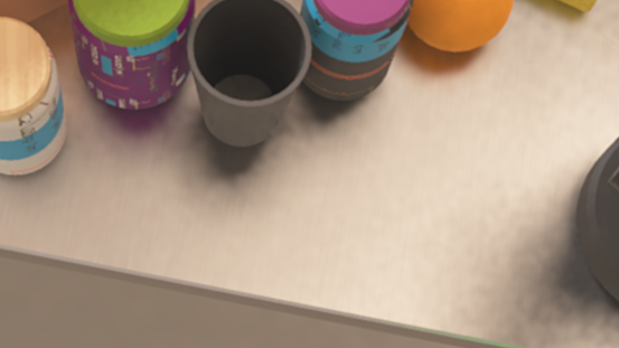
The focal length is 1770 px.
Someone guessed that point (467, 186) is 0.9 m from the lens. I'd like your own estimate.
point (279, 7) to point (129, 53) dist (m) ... 0.09
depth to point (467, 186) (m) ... 1.08
